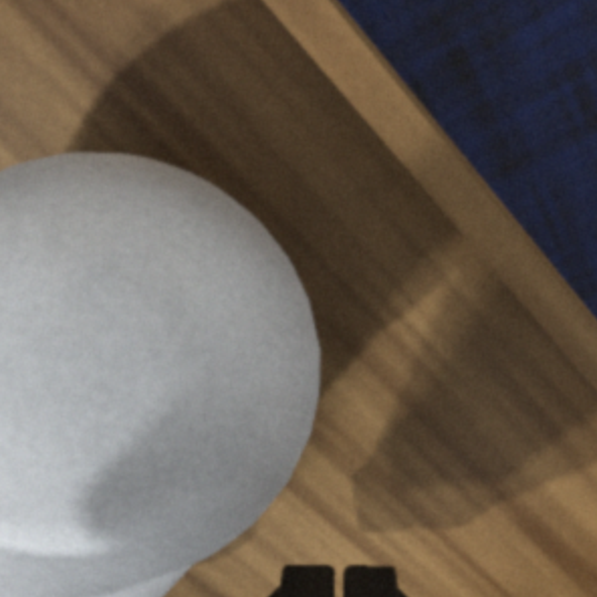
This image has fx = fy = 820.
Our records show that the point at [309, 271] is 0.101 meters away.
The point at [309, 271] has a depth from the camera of 0.101 meters.
